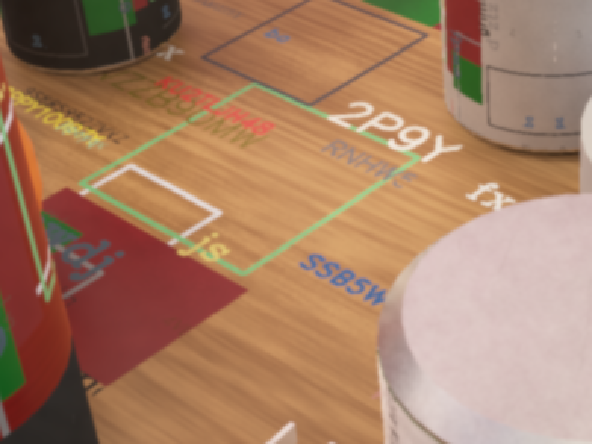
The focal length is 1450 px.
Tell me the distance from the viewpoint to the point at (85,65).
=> about 52.8 centimeters
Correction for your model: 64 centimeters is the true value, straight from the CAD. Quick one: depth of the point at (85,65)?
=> 64 centimeters
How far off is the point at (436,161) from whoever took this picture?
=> about 56.8 centimeters
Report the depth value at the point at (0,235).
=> about 37.1 centimeters
